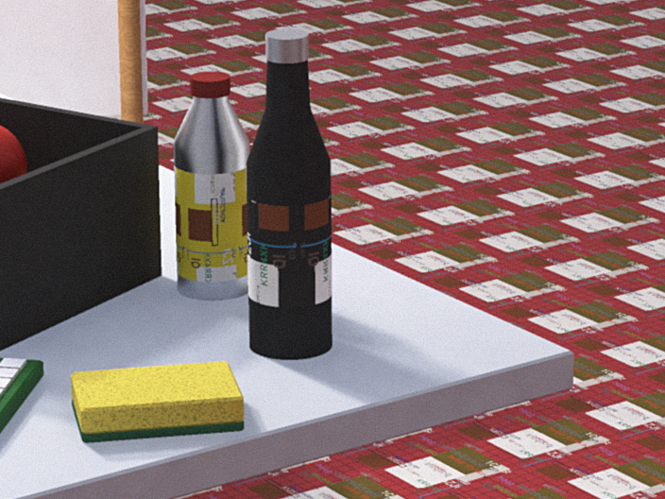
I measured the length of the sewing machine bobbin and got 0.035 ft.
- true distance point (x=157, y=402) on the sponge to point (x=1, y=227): 0.7 ft
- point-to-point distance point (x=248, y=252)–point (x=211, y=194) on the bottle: 0.4 ft
